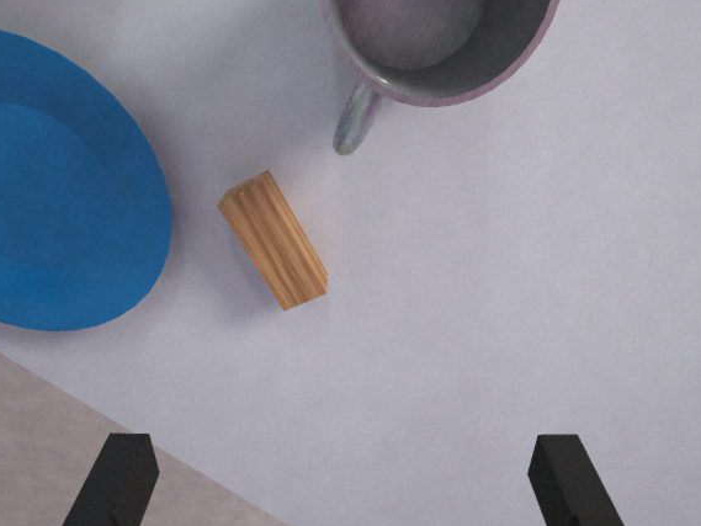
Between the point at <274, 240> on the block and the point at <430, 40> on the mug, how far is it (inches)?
5.4
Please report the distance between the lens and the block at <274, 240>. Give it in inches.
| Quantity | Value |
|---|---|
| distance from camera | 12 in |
12
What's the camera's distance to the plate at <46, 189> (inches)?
12.4
